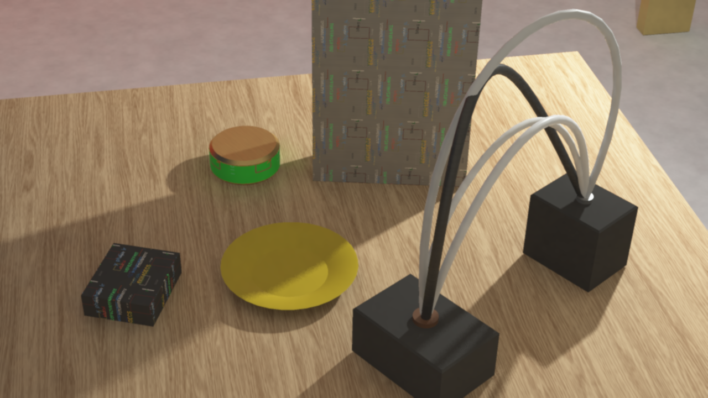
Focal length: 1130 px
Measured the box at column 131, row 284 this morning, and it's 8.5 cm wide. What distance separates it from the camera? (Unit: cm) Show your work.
Real size = 8.5 cm (from the question)
Edge pixels: (92, 277), (172, 290)
Size in the image = sqrt((172 - 92)^2 + (290 - 277)^2) = 81 px
Depth = focal length * real size / size in the image = 1130 * 8.5 / 81 = 118.6 cm
